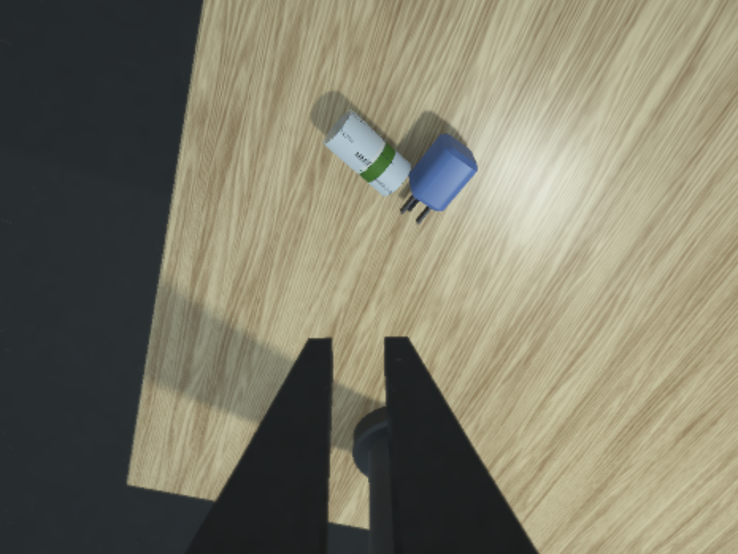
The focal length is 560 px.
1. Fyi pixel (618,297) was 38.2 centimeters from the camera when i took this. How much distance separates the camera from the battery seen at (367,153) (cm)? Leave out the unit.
29.9
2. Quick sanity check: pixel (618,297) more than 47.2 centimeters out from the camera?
No.
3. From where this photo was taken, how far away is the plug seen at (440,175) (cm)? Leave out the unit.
30.1
